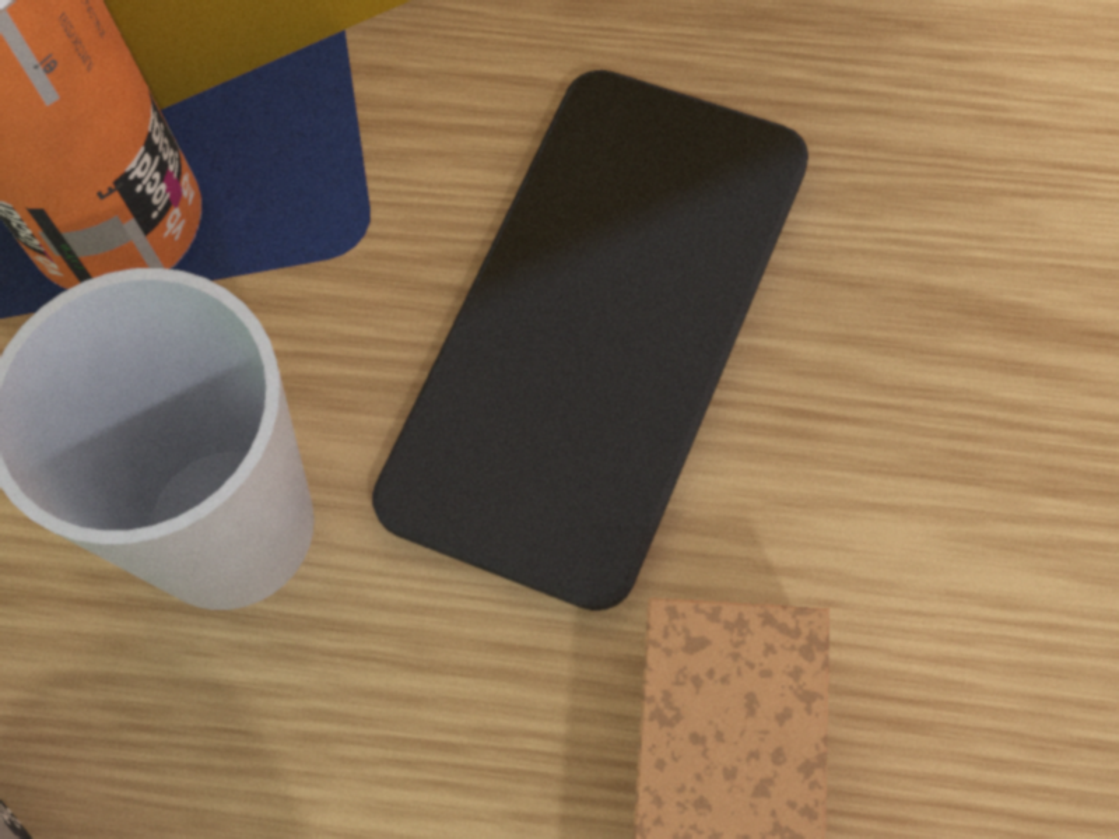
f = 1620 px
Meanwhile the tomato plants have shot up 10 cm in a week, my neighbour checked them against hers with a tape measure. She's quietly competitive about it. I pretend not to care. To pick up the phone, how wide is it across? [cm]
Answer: Approx. 7.6 cm
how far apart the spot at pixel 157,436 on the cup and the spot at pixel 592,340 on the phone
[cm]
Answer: Approx. 12.1 cm
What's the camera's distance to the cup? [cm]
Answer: Approx. 43.4 cm
